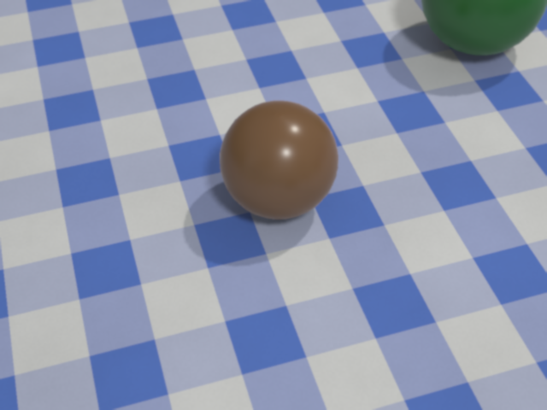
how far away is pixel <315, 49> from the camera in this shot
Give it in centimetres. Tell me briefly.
The distance between the lens and pixel <315, 49> is 35.6 cm.

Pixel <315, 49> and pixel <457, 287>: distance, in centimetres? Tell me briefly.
As the crow flies, pixel <315, 49> to pixel <457, 287> is 13.4 cm.

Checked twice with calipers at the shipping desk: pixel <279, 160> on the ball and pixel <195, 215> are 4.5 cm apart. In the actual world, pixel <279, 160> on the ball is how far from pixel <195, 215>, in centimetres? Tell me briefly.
Pixel <279, 160> on the ball and pixel <195, 215> are 4.5 cm apart.

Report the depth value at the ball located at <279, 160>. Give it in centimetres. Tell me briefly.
The range from the camera to the ball located at <279, 160> is 25.9 cm.

